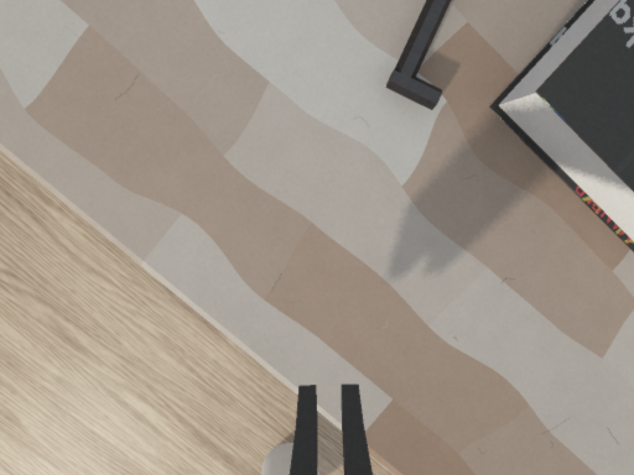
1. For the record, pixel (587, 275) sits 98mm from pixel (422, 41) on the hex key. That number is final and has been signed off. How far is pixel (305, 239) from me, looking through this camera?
212mm
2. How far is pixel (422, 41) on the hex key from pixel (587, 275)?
98mm
